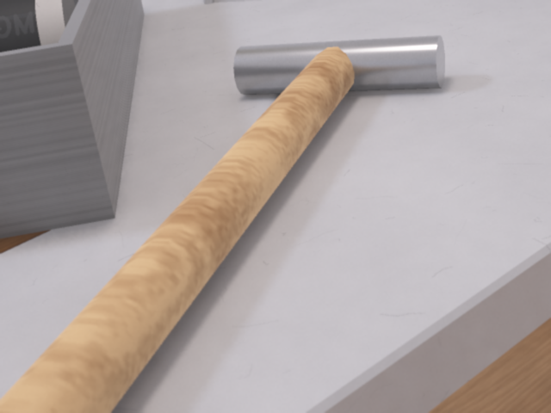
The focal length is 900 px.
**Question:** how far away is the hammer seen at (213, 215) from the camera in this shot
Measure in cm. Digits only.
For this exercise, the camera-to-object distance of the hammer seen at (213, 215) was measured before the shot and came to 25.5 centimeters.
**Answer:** 25.5

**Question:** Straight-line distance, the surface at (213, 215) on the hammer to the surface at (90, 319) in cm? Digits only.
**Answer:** 5.9

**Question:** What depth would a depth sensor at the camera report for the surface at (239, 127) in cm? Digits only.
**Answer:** 37.3

